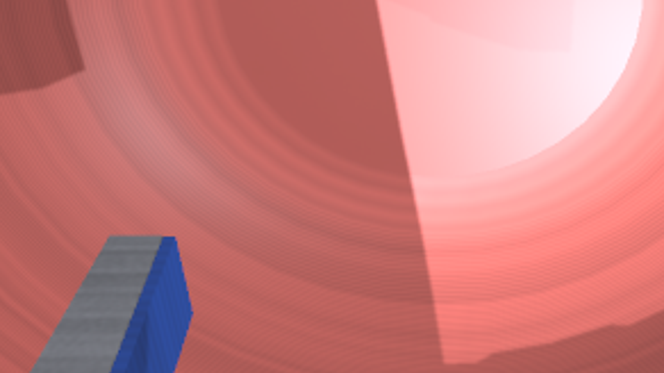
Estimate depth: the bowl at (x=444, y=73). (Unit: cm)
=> approx. 15.1 centimetres
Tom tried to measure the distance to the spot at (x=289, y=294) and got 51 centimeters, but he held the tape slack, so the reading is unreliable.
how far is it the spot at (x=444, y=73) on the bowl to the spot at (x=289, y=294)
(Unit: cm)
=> approx. 4.9 centimetres
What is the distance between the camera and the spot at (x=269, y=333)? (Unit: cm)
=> approx. 17 centimetres
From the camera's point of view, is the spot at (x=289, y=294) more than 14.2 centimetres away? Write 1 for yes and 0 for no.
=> 1
